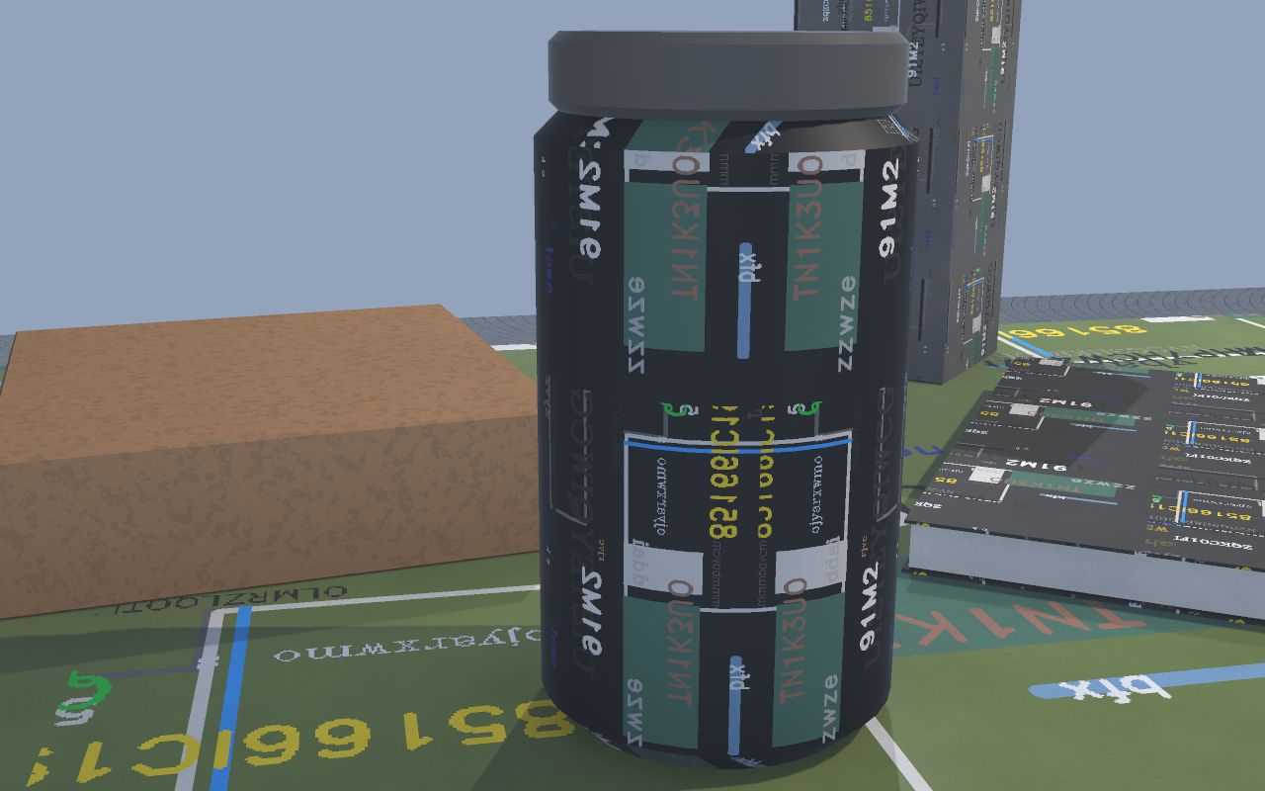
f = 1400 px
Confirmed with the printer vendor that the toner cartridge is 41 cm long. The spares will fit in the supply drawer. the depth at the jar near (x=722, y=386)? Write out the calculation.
Real size ~ 13.8 cm
Edges: (727, 31), (727, 768)
Apparent size = 768 - 31 = 737 px
Depth = focal length * real size / apparent size = 1400 * 13.8 / 737 = 26.2 cm
